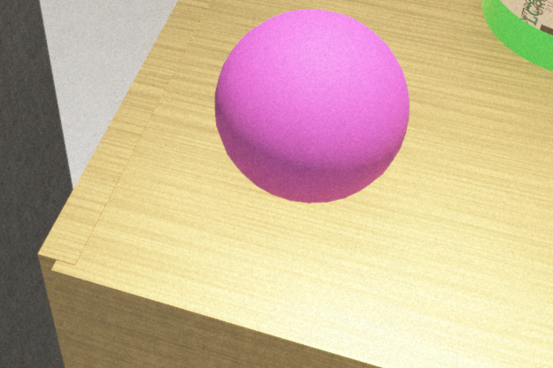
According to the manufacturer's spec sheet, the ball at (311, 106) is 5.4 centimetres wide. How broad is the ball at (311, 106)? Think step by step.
Physical size = 5.4 cm (as stated)
So the width is 5.4 cm.
